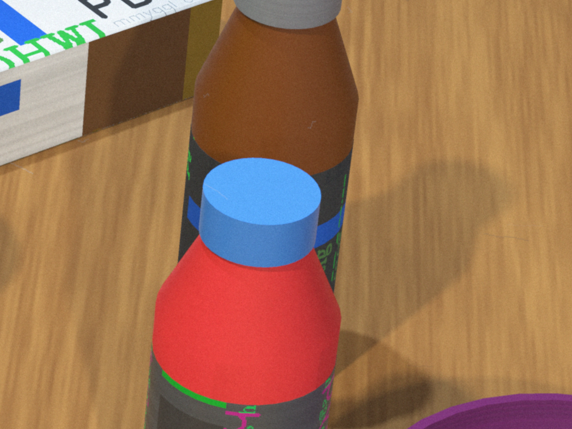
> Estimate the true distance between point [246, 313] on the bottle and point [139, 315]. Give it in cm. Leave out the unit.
16.3
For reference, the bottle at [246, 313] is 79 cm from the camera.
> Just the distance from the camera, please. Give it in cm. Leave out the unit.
79
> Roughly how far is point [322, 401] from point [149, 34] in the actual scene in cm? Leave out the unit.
24.1
